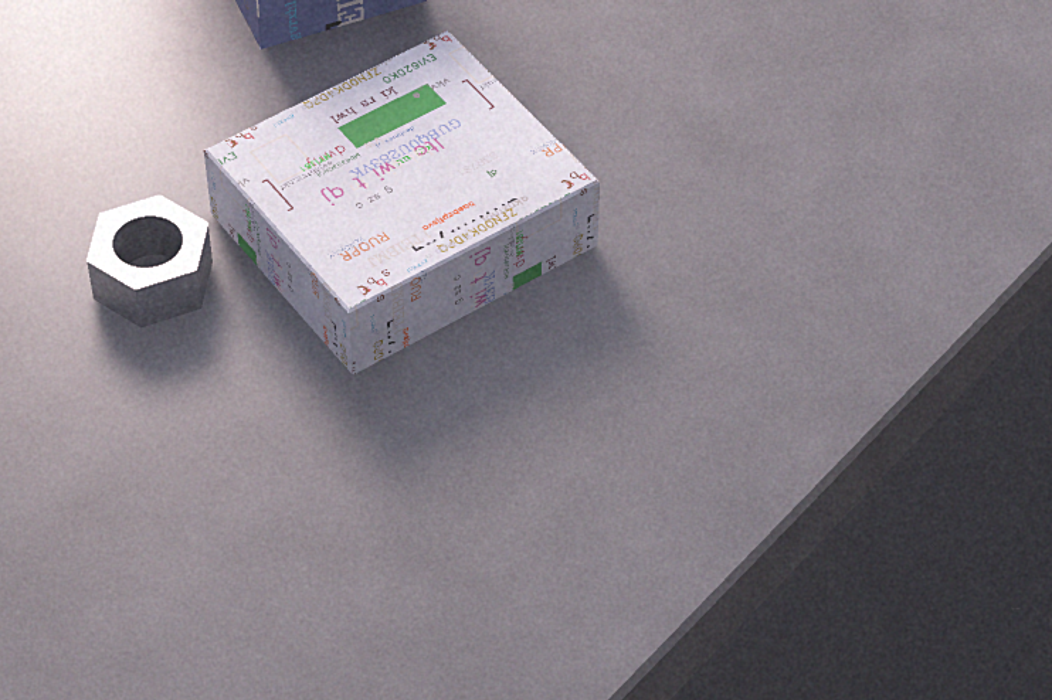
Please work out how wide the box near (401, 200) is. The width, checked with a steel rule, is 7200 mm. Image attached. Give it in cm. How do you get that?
7200 mm can't be right, so I'll go by the picture.
Depth ≈ 84.5 cm
Edges: (263, 270), (541, 123)
Size in the image = √((541 - 263)² + (270 - 123)²) = 314 px
Focal length ≈ 2910 px
Actual size = depth × size in the image / focal length = 84.5 × 314 / 2910 = 9.1 cm
